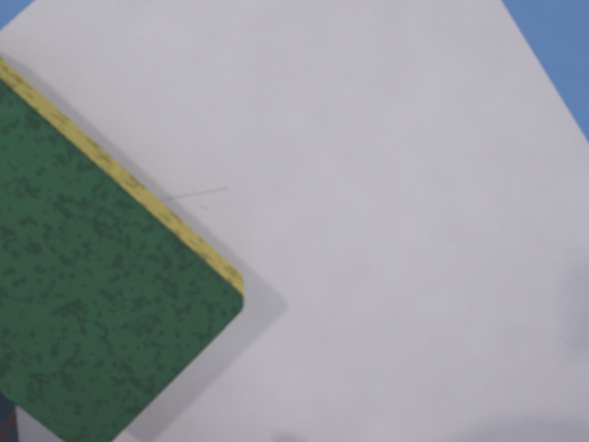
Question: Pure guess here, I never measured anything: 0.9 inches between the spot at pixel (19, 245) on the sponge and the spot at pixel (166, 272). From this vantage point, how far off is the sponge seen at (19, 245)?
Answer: 6 inches

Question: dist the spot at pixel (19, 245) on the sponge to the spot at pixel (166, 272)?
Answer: 1.5 inches

